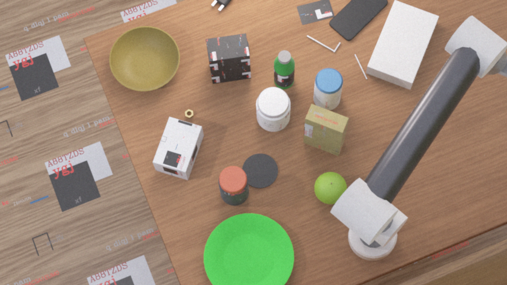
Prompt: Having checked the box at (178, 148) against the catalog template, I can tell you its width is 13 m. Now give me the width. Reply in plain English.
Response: About 0.09 m, going by the photo. Is 13 m a typo?

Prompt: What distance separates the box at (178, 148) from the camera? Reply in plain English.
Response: Estimated at 2.4 m.

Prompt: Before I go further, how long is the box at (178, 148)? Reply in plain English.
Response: Somewhere around 0.13 m.

